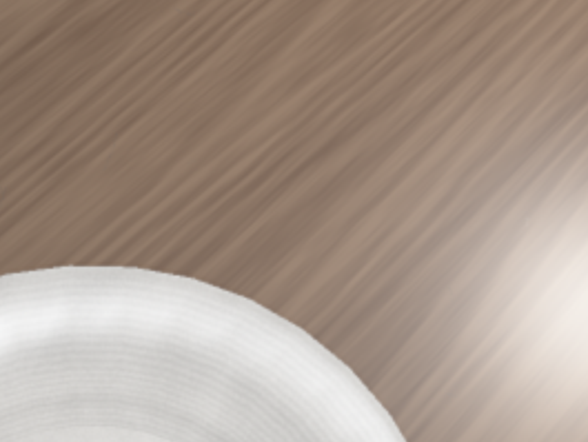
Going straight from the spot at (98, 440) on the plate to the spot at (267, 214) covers 8.6cm.
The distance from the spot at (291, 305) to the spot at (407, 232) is 4.4cm.
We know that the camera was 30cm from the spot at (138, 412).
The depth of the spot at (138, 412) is 30cm.
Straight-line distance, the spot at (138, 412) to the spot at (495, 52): 16.1cm.
